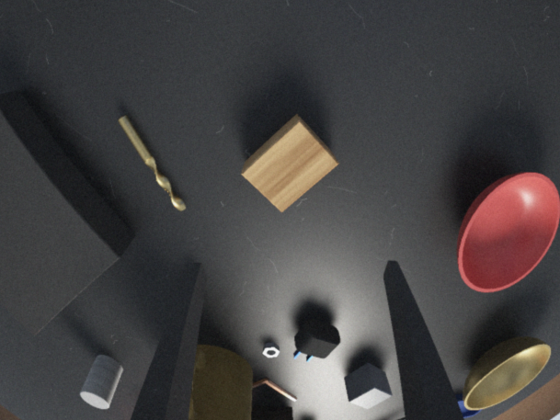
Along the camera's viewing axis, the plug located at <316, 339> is 9.1 in out.
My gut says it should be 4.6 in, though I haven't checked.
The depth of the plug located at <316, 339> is 9.1 in.
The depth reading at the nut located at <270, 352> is 10.4 in.
